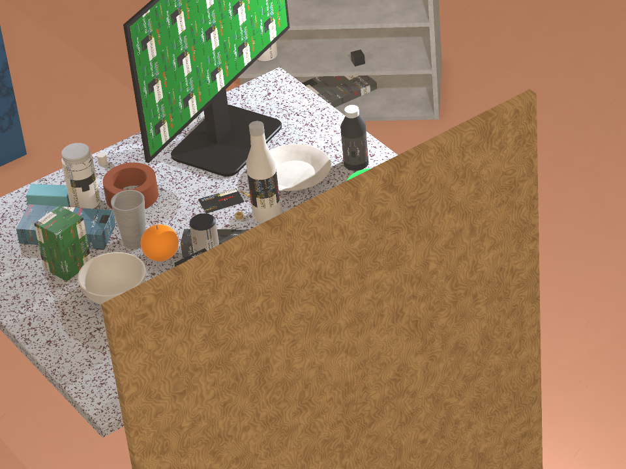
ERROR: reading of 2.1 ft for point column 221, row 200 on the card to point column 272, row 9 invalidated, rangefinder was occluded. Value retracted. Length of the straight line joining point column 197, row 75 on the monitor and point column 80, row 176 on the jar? 1.1 ft
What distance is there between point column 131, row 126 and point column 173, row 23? 6.2 ft
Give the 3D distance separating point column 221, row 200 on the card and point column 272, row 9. 1.5 ft
